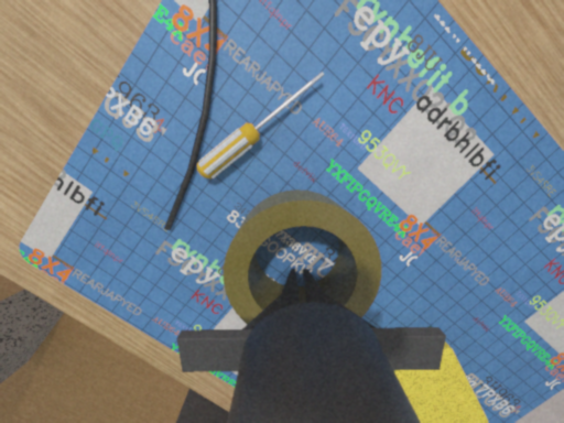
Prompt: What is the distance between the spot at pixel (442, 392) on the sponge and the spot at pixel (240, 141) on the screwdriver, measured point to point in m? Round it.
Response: 0.29

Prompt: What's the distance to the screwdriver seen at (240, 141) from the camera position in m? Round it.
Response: 0.16

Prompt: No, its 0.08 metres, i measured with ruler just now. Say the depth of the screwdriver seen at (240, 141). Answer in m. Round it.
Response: 0.08

